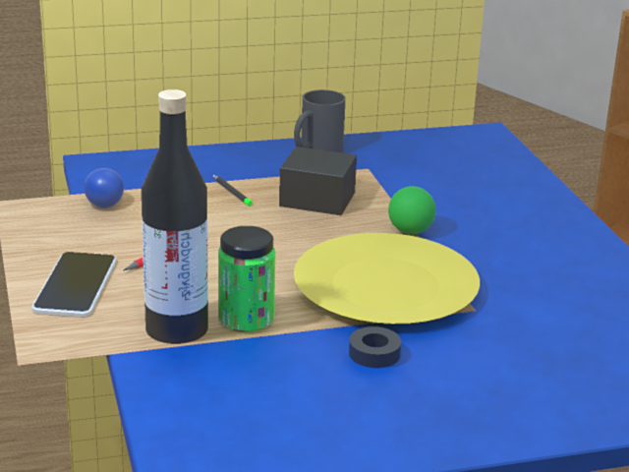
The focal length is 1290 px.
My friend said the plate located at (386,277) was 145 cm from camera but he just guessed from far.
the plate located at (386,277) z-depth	169 cm
